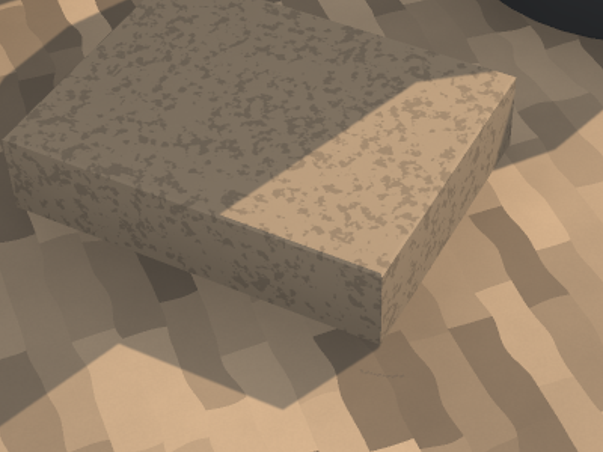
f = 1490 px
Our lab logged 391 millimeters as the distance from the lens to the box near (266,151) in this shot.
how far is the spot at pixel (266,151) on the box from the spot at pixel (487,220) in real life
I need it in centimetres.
6.5 cm
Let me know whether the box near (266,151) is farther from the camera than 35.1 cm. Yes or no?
Yes.
